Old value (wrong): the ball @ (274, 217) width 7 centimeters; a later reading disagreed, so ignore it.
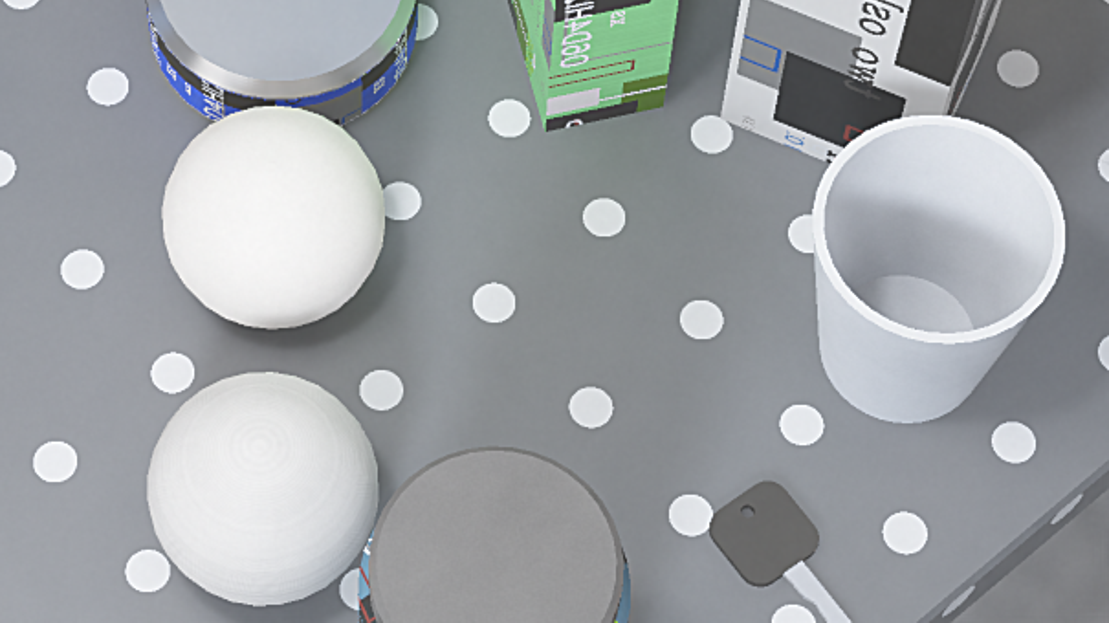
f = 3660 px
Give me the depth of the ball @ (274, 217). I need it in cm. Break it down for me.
Real span ~ 6.5 cm
Edge pixels: (164, 218), (384, 218)
Span in the image = 384 - 164 = 220 px
Distance = focal length * real span / span in the image = 3660 * 6.5 / 220 = 108.1 cm
